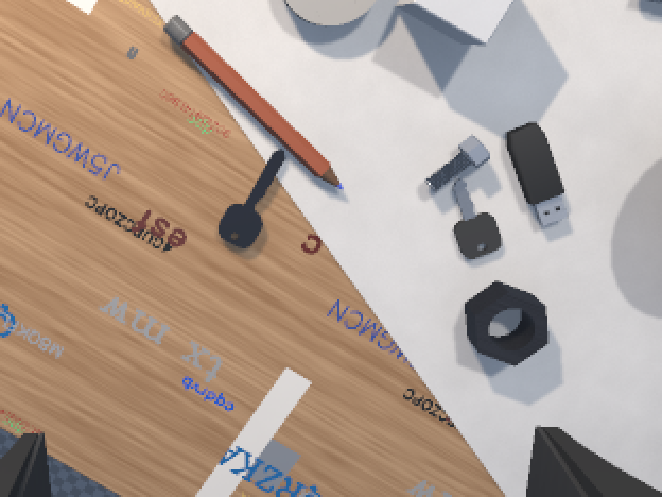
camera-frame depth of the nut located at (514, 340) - 377 millimetres
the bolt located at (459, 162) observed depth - 349 millimetres
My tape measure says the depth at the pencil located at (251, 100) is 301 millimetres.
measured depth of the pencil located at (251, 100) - 301 millimetres
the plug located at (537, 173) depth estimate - 325 millimetres
